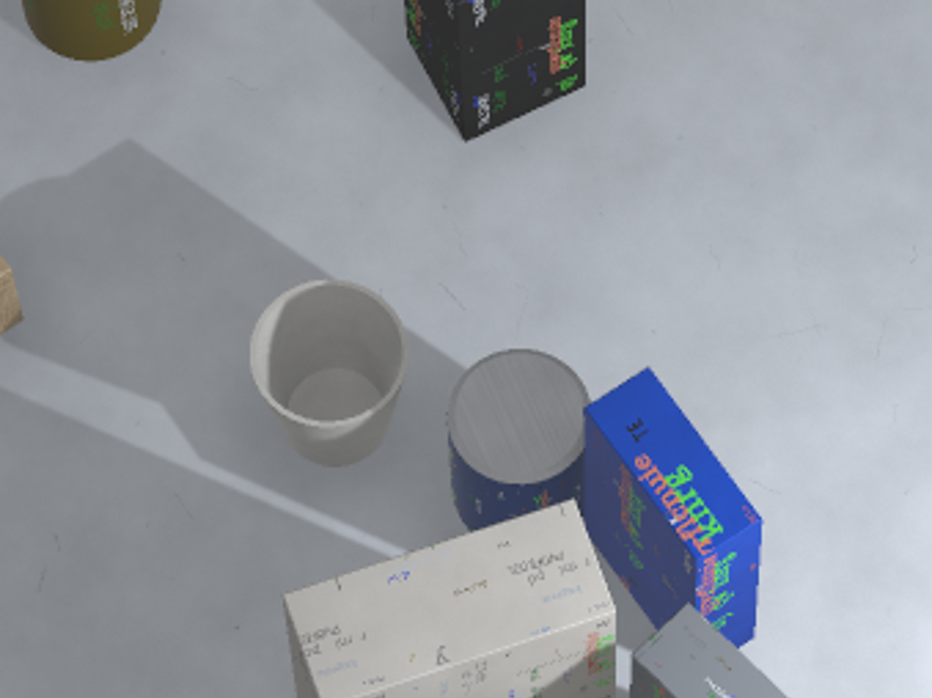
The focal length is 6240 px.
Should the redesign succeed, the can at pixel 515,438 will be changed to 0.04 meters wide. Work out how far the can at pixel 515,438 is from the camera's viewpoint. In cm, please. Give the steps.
Actual size ≈ 6.7 cm
Endpoints: (449, 441), (581, 441)
Size in the image = 581 − 449 = 132 px
Distance from the camera = focal length × actual size / size in the image = 6240 × 6.7 / 132 = 316.7 cm
